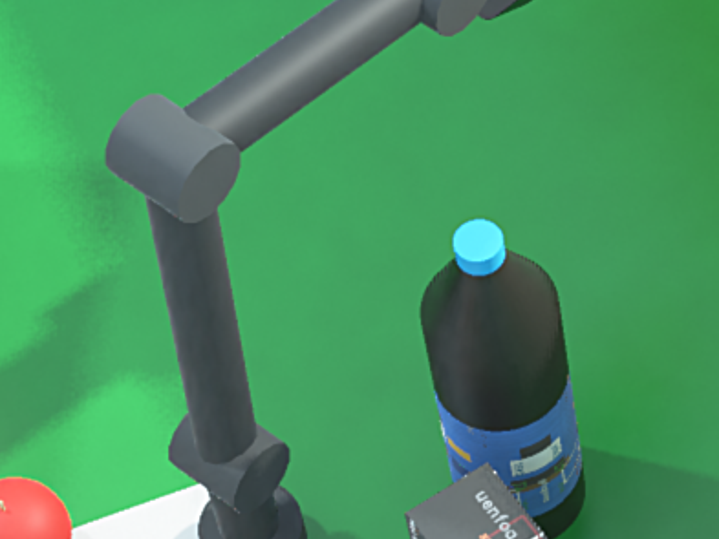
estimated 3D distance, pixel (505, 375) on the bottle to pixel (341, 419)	0.9 ft
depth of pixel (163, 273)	7.6 ft
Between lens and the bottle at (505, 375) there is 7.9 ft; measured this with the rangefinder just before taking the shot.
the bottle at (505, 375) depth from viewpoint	7.9 ft
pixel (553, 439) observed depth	8.2 ft
